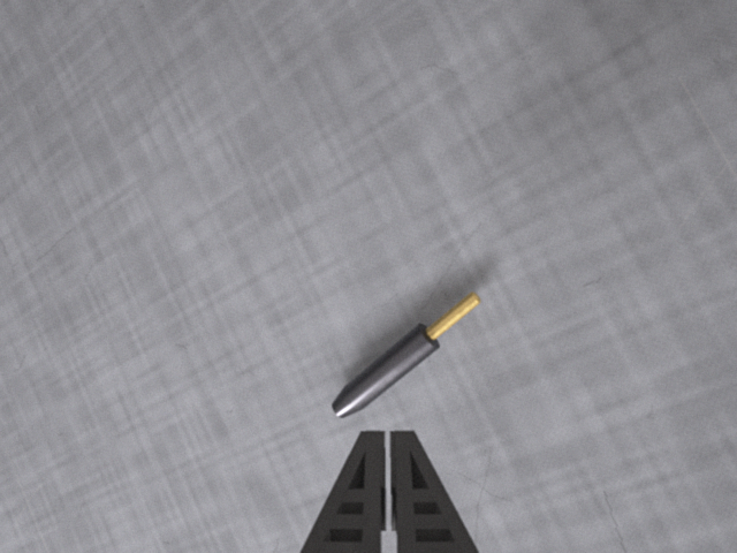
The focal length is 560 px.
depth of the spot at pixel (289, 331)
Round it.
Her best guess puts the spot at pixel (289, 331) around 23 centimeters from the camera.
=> Approximately 18 centimeters
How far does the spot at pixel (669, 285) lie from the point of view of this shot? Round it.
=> Approximately 14 centimeters
